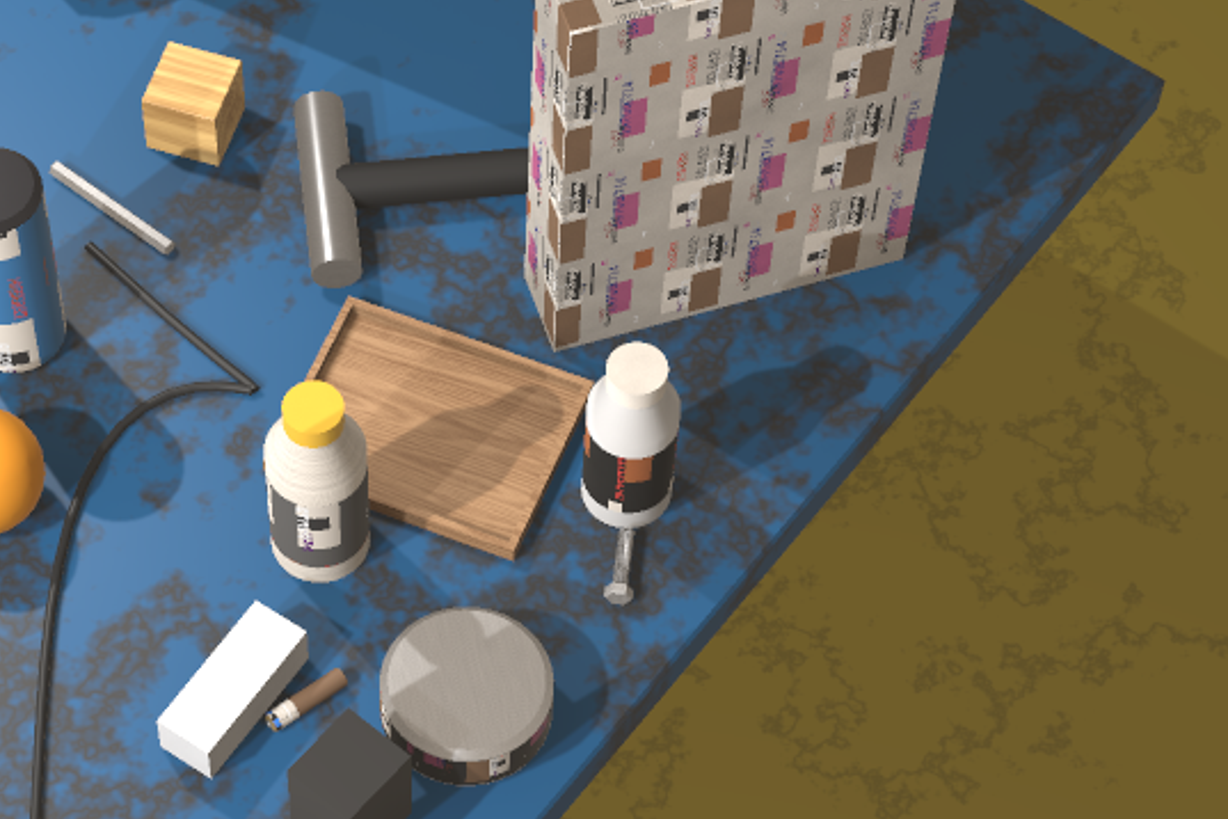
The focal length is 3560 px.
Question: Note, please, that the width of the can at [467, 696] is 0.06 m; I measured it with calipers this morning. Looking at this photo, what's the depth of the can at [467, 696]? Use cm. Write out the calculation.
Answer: Real size ≈ 6.0 cm (your figure)
Edge pixels: (380, 696), (552, 696)
Size in pixels = 552 - 380 = 172 px
Depth = focal length × real size / size in pixels = 3560 × 6.0 / 172 = 124.2 cm
